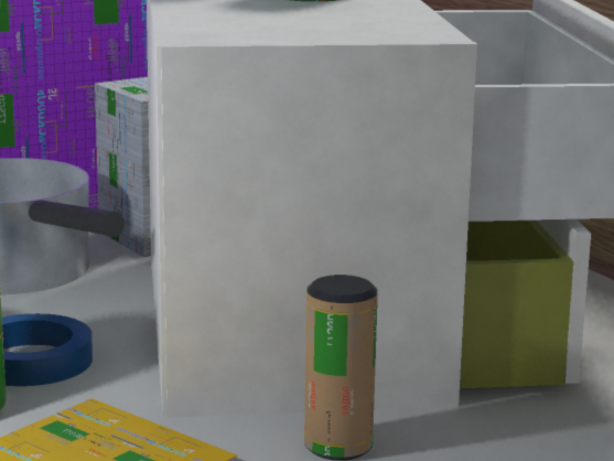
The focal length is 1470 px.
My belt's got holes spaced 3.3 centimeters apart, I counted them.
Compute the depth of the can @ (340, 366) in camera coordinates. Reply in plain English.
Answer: I'd say 108.9 centimeters.
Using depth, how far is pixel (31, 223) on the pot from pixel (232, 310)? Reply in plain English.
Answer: I get 35 centimeters.
